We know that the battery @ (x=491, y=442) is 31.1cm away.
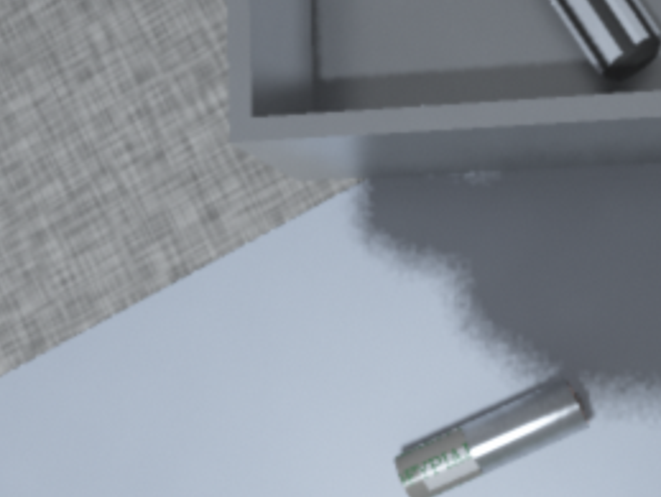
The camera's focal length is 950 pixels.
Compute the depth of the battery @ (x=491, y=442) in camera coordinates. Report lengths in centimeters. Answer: 31.1cm
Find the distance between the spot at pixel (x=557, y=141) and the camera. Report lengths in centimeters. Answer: Approximately 28.2cm
